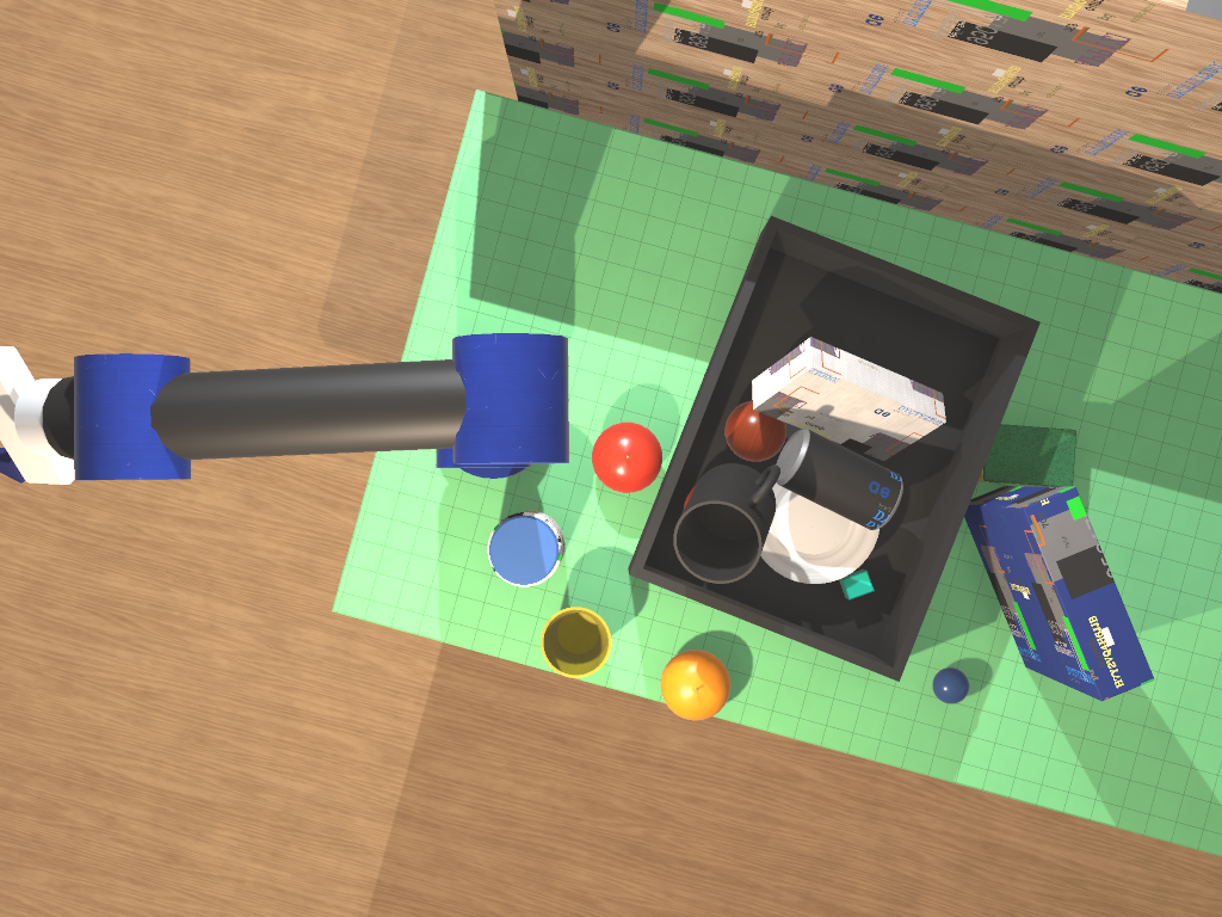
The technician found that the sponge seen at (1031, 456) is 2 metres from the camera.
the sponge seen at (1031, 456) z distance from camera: 2 metres
